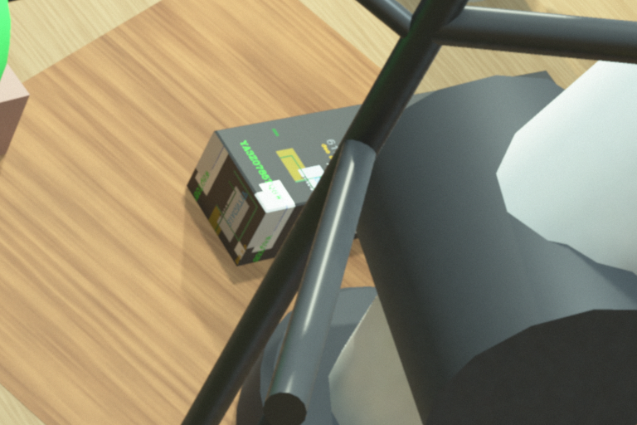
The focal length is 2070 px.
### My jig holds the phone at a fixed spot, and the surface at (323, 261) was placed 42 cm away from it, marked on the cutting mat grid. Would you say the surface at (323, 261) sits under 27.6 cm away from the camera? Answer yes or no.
No.

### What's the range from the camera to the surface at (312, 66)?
About 93.1 cm.

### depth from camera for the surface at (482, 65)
About 97.8 cm.

